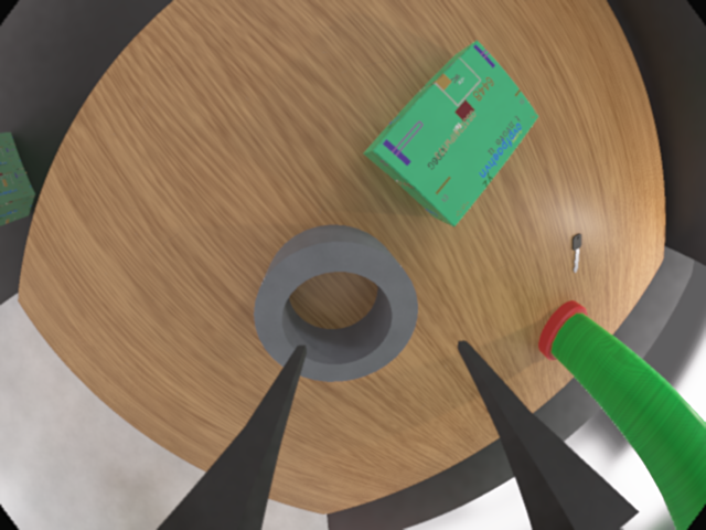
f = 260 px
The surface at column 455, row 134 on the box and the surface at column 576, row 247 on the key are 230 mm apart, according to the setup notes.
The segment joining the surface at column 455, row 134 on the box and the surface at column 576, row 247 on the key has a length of 230 mm.
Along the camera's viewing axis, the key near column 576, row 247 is 239 mm out.
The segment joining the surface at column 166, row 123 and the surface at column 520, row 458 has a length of 277 mm.
